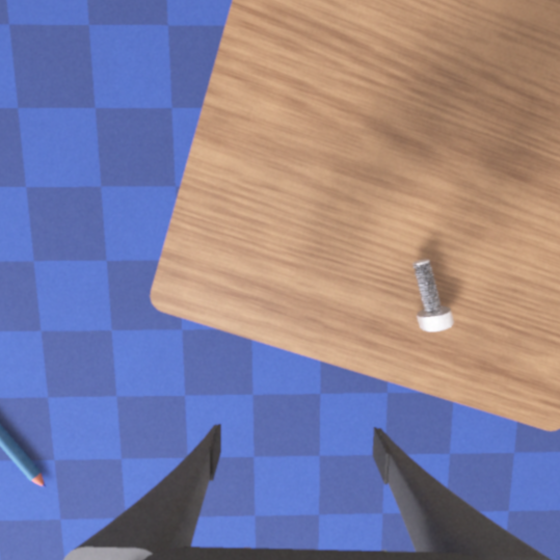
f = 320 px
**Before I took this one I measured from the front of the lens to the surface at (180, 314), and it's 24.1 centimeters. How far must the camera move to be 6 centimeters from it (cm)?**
18.1 centimeters

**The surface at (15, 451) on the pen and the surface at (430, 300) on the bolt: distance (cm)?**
approx. 33.1 centimeters

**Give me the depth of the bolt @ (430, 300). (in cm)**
approx. 22.6 centimeters

